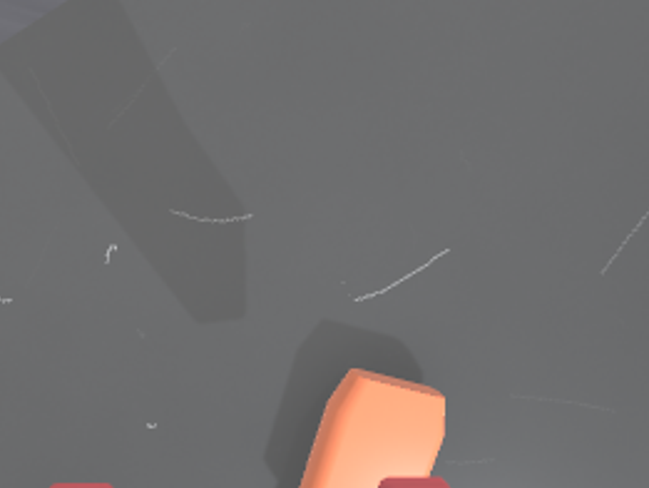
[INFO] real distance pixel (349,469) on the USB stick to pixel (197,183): 2 inches
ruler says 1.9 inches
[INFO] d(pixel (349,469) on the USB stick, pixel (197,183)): 1.9 inches
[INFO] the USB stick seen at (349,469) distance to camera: 4.6 inches
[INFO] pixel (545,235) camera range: 5.1 inches
